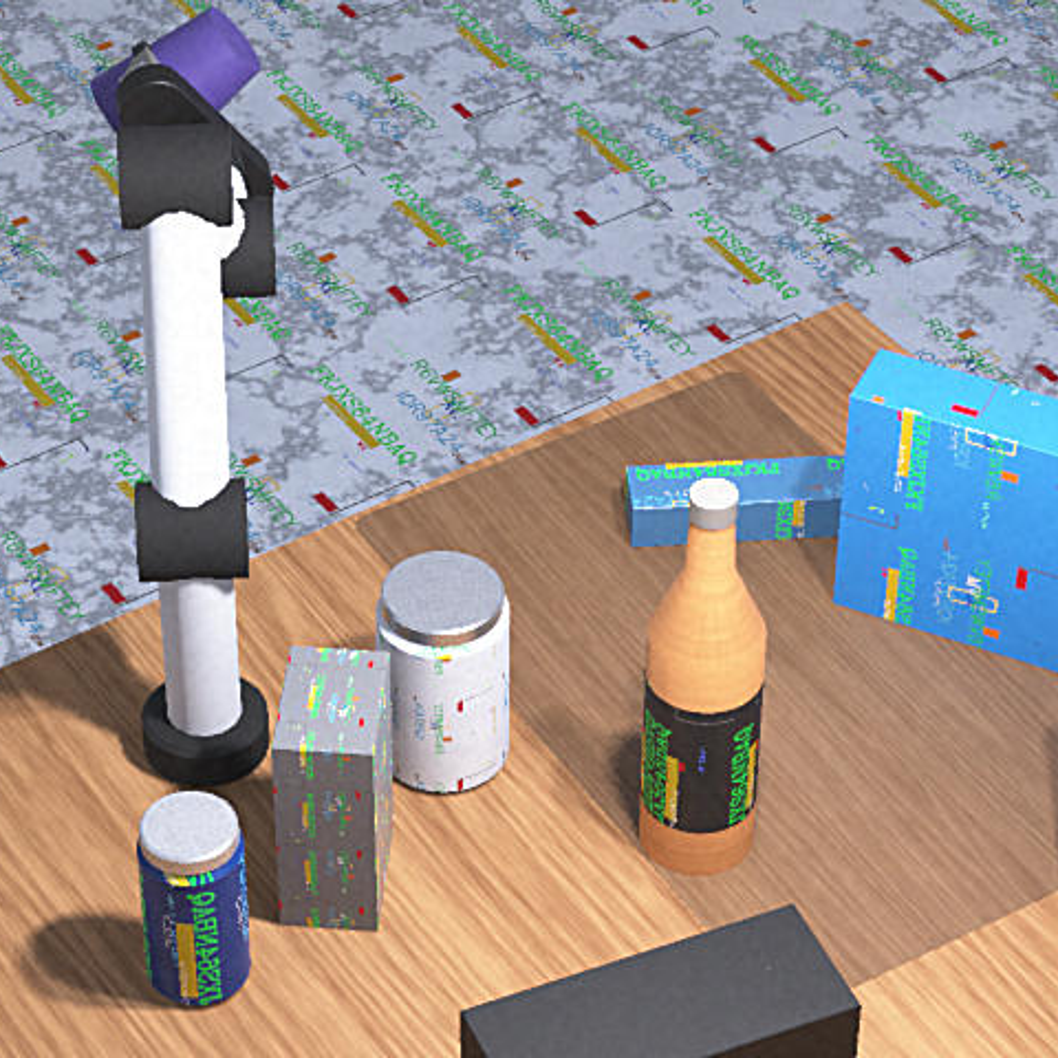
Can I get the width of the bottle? 0.07 m.
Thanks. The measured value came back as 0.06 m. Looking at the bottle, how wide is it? 0.06 m.
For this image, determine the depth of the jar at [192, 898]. 1.93 m.
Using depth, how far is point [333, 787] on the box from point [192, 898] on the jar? 0.09 m.
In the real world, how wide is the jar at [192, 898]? 0.05 m.
